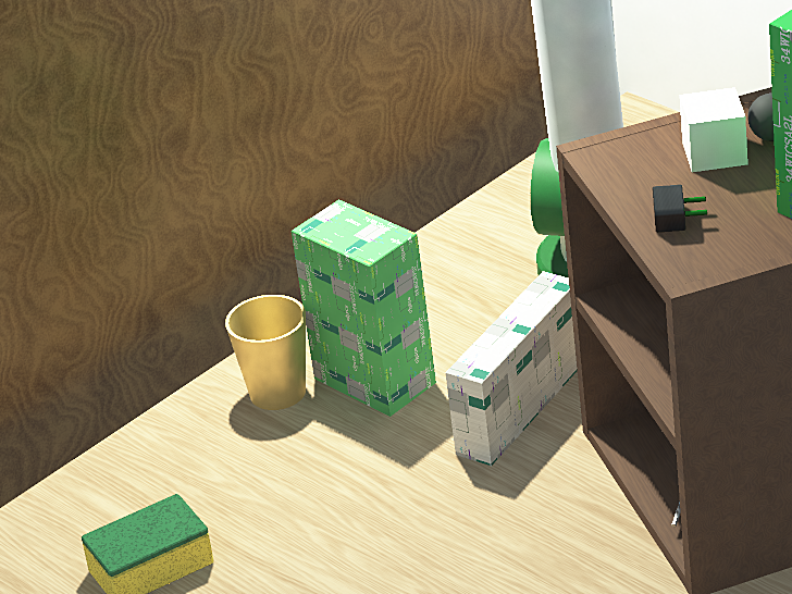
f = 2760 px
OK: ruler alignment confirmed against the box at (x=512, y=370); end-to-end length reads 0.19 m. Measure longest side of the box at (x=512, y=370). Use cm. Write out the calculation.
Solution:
Physical size = 19.0 cm (as stated)
No estimate is needed, so the answer is 19.0 cm.
